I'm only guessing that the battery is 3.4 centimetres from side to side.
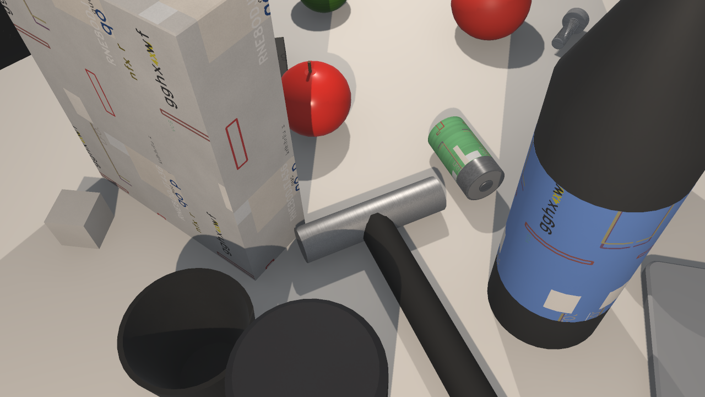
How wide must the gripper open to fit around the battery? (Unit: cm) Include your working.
Distance: about 44.6 cm
Edges: (448, 171), (482, 144)
Span in pixels = sqrt((482 - 448)^2 + (171 - 144)^2) = 43 px
Focal length: about 590 px
Actual span = distance * span in pixels / focal length = 44.6 * 43 / 590 = 3.3 cm
